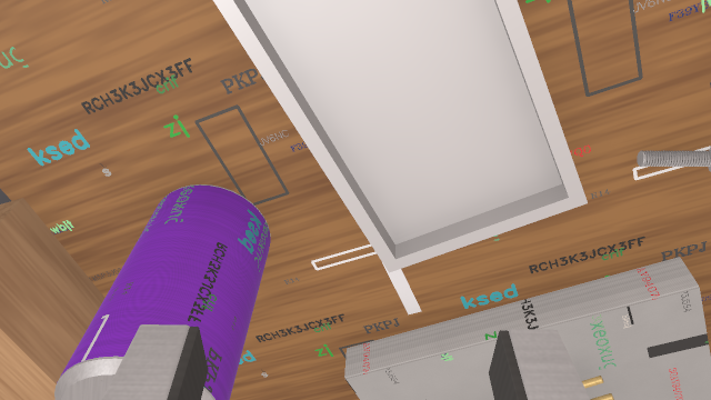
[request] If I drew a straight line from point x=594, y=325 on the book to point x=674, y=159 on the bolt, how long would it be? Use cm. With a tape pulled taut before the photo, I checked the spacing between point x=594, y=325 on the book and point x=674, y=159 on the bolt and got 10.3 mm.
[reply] About 10.3 centimetres, going by the photo. Is 10.3 mm a typo?
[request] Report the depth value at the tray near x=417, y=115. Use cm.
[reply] 26.7 centimetres
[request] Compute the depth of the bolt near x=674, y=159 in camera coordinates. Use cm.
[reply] 26.8 centimetres
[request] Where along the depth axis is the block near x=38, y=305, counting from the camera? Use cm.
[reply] 30.3 centimetres
